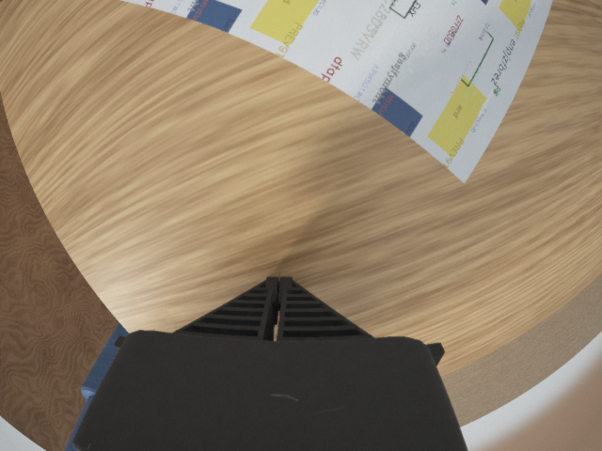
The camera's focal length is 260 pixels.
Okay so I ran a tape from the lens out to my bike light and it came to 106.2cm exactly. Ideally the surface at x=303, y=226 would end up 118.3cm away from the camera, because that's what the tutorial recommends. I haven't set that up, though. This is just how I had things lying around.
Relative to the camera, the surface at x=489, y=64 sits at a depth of 8.5cm.
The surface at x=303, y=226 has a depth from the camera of 11.9cm.
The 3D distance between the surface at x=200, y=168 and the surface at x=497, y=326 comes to 23.9cm.
